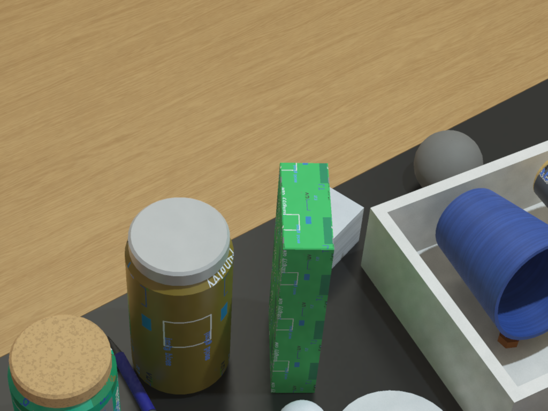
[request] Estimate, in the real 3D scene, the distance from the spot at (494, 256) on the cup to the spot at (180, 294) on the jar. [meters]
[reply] 0.242 meters
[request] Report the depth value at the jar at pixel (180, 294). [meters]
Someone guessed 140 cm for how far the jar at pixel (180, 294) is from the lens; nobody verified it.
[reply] 0.843 meters
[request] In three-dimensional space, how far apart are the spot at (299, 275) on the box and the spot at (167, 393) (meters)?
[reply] 0.171 meters
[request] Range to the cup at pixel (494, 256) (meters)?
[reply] 0.919 meters
